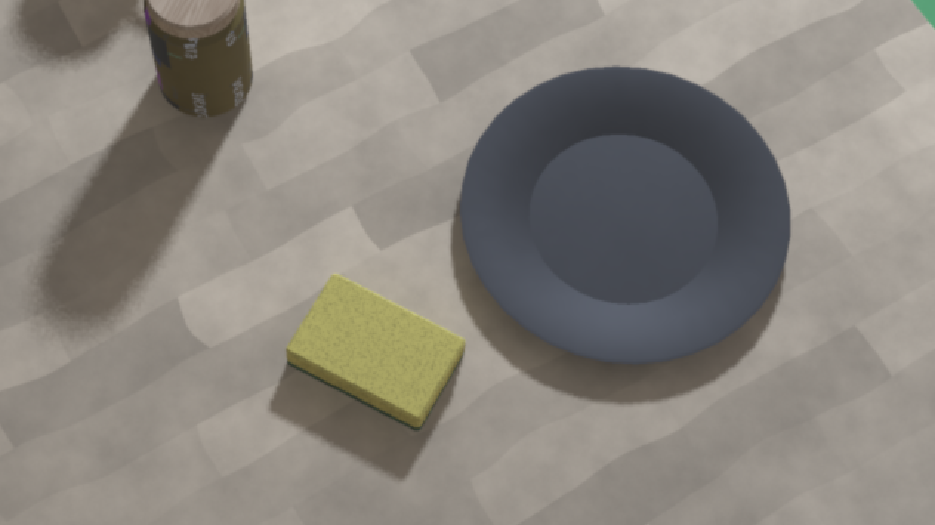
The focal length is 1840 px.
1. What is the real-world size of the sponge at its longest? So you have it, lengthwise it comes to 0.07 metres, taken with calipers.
0.07 metres
